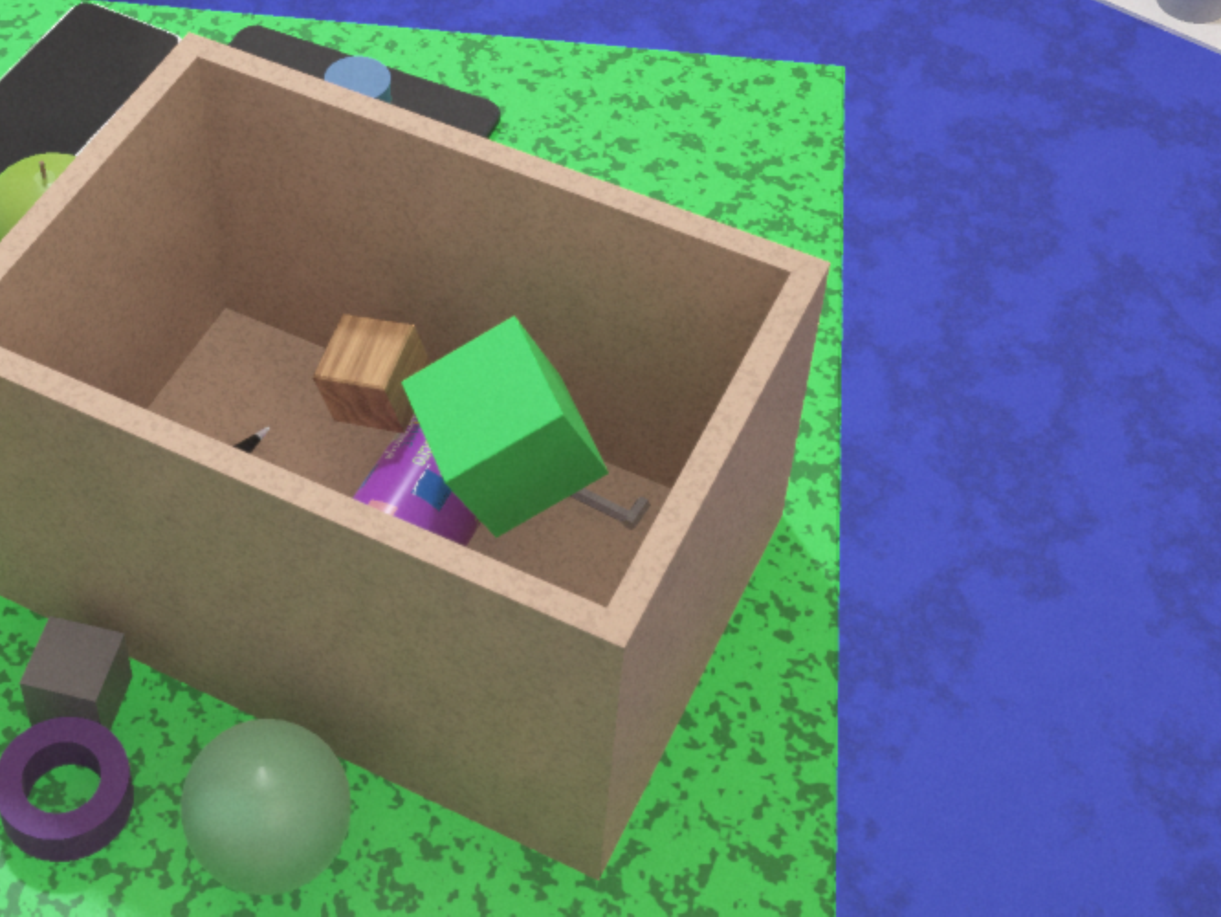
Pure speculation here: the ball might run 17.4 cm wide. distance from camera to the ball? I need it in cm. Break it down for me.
Actual size ≈ 6.5 cm
Endpoints: (182, 806), (351, 806)
Size in the image = 351 − 182 = 169 px
Focal length ≈ 2160 px
Depth = focal length × actual size / size in the image = 2160 × 6.5 / 169 = 83.1 cm
